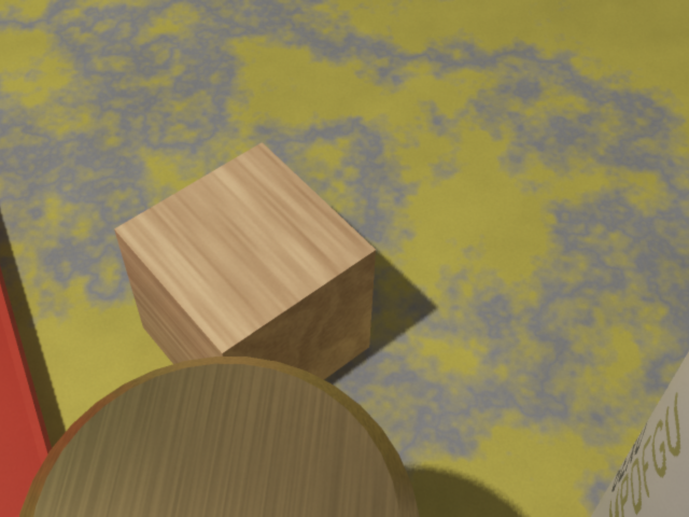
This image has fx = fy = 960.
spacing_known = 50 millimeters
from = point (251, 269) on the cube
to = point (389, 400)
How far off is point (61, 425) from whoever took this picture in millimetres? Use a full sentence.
The camera is separated from point (61, 425) by 217 millimeters.
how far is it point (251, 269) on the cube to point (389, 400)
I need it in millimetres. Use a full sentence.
Measured point to point, point (251, 269) on the cube and point (389, 400) are 50 millimeters apart.
